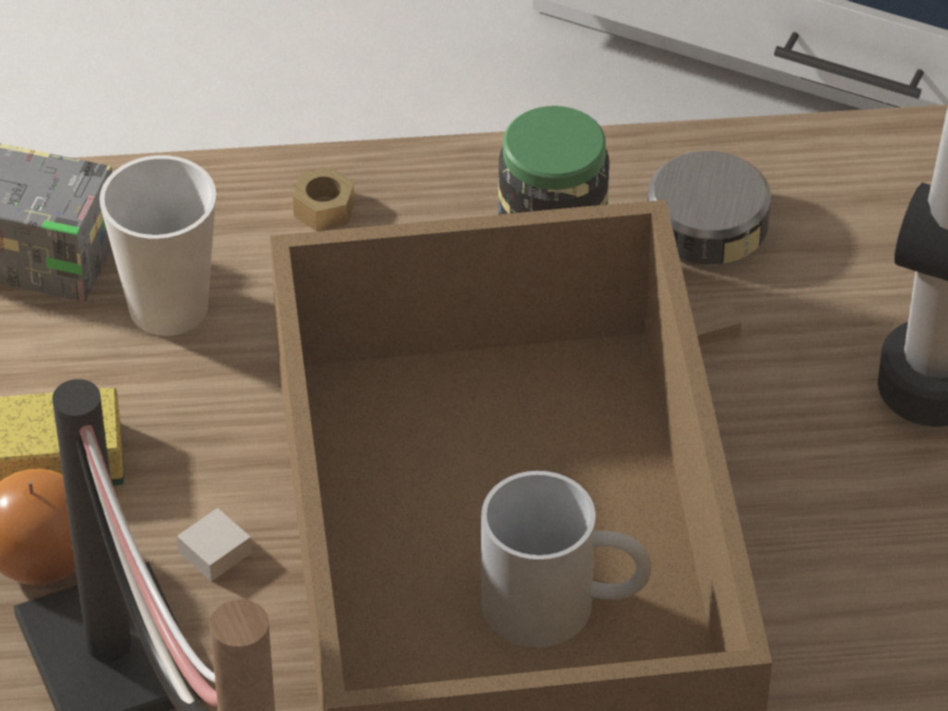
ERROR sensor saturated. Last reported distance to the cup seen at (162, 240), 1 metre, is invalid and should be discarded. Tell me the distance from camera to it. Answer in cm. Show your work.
Actual span: about 12.3 cm
Edge pixels: (157, 155), (157, 334)
Span in pixels = 334 - 155 = 179 px
Focal length: about 3460 px
Distance from the camera = focal length * actual span / span in pixels = 3460 * 12.3 / 179 = 237.8 cm
